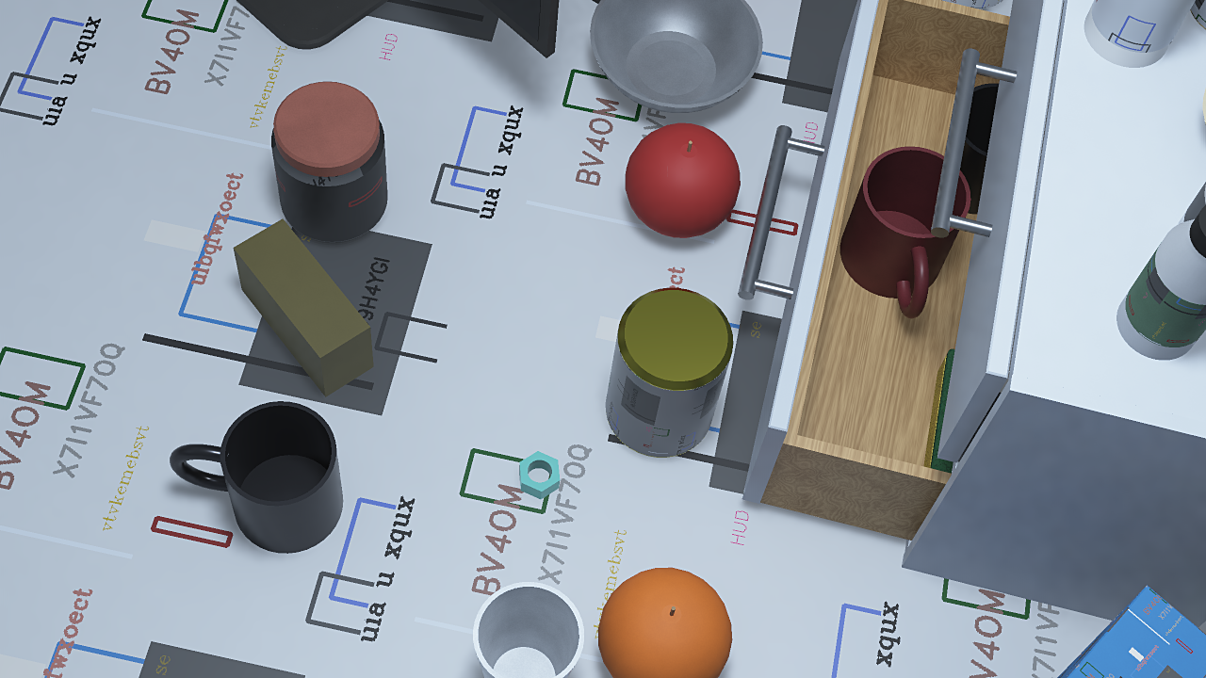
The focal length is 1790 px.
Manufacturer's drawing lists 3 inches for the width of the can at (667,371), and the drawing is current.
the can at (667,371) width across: 3 inches
